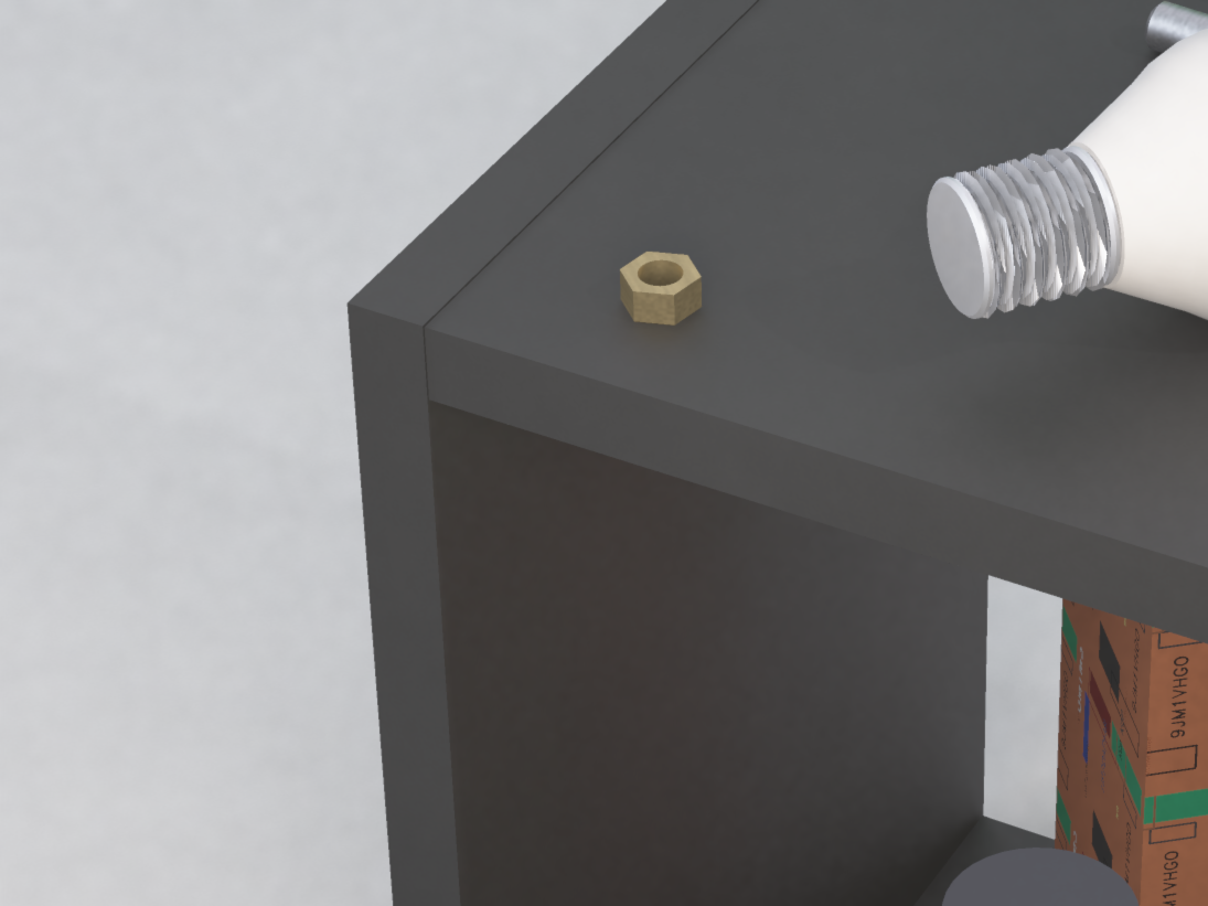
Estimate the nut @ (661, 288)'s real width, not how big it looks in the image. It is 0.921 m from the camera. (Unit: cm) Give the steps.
Depth = 92.1 cm (your figure)
Edges: (620, 288), (701, 288)
Apparent size = 701 - 620 = 81 px
Focal length ~ 4870 px
Physical size = depth * apparent size / focal length = 92.1 * 81 / 4870 = 1.5 cm
